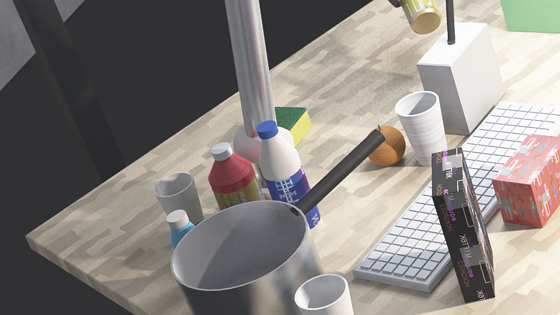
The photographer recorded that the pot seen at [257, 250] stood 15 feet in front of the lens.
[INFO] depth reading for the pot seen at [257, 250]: 15 feet.
